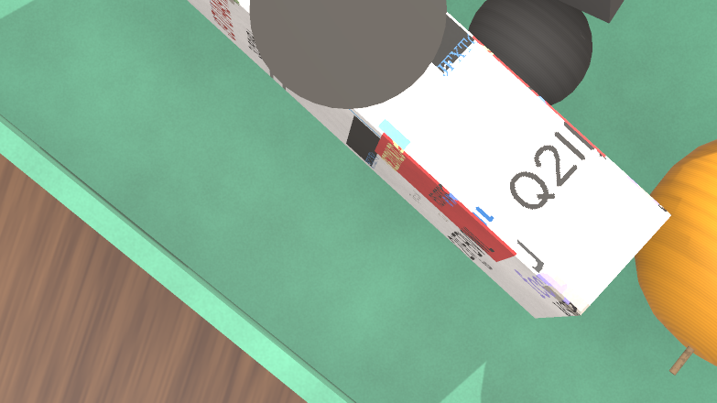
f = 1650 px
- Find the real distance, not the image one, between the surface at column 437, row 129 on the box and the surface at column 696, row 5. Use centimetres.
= 14.8
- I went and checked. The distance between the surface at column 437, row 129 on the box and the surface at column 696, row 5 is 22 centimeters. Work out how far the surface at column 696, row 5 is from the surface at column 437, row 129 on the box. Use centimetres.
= 22
